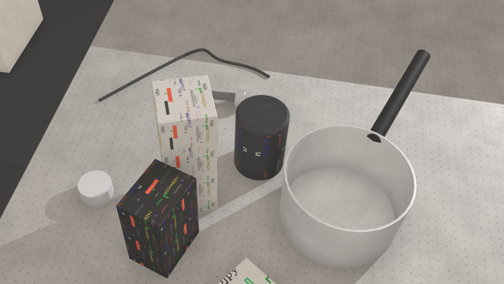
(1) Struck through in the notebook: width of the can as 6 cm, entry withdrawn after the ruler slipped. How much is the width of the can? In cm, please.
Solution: 7.2
